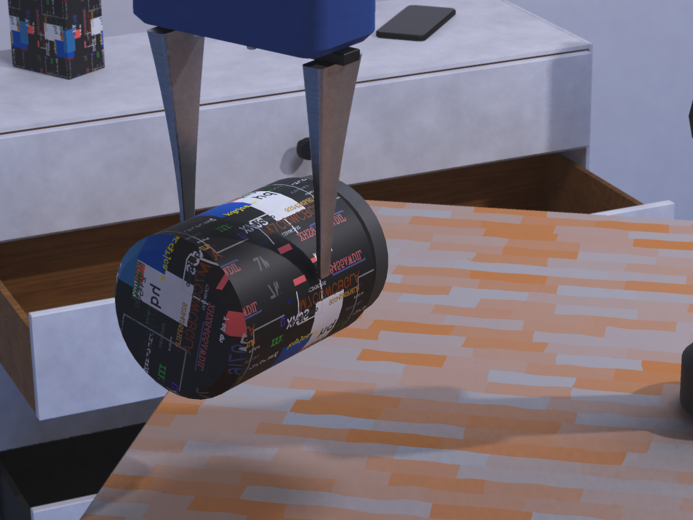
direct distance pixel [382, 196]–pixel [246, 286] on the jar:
1.701 m
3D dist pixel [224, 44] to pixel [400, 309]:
1.363 m
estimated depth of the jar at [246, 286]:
1.053 m
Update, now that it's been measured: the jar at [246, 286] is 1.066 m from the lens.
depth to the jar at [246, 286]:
1.066 m
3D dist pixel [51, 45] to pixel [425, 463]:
1.506 m
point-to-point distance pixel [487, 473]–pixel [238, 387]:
0.187 m
